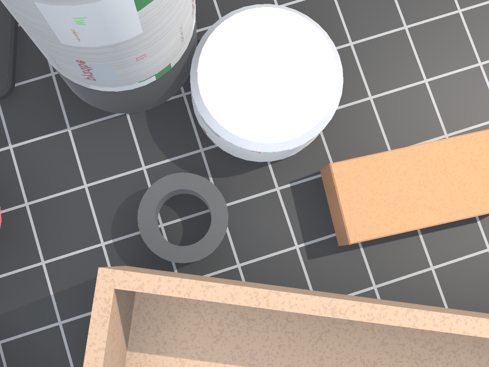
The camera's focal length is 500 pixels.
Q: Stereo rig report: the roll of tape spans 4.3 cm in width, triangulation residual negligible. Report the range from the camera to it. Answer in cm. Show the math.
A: Actual size = 4.3 cm (as stated)
Endpoints: (150, 249), (214, 186)
Size in the image = sqrt((214 - 150)^2 + (249 - 186)^2) = 90 px
Depth = focal length * actual size / size in the image = 500 * 4.3 / 90 = 23.9 cm
